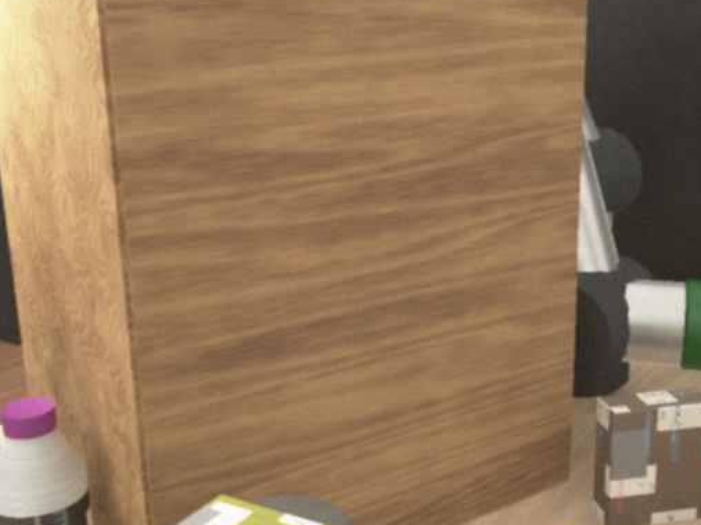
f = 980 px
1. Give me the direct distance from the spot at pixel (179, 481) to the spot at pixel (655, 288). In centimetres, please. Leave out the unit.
40
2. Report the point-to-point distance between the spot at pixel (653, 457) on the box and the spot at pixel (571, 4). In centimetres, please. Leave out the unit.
30.6
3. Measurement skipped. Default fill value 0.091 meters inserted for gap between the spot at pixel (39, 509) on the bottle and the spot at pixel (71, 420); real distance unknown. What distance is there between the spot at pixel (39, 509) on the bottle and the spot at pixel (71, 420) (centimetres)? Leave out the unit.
9.3
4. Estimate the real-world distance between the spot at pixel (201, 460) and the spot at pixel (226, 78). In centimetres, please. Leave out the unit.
21.2
